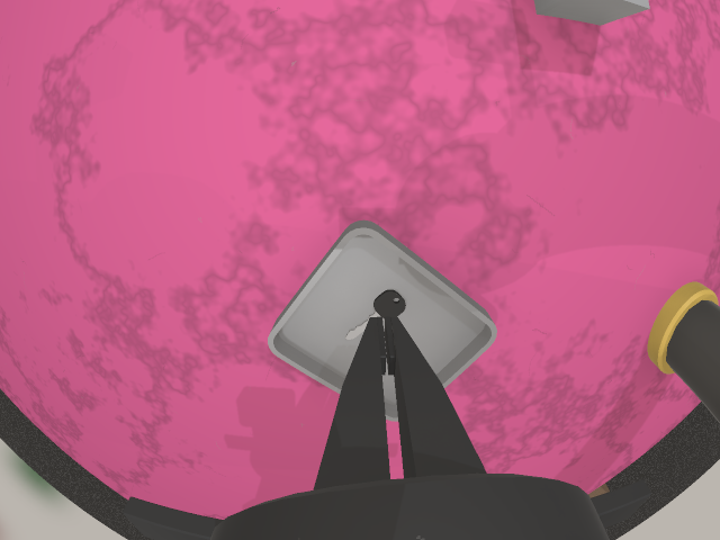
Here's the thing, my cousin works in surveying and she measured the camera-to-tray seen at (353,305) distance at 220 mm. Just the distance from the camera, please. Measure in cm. 22 cm
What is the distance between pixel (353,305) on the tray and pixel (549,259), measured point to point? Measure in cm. Around 13.4 cm
